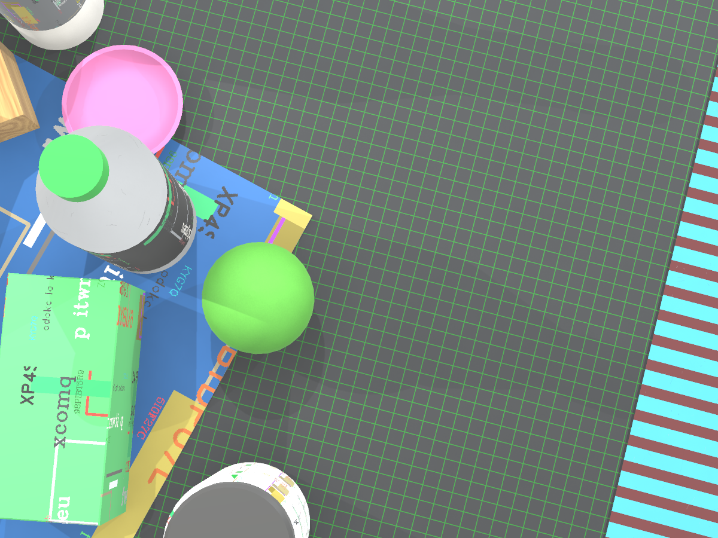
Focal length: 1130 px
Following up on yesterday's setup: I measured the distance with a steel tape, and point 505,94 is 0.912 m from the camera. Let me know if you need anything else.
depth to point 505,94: 0.912 m
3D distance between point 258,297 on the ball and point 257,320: 0.016 m
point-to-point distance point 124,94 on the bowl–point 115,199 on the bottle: 0.228 m
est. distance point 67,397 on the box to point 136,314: 0.096 m
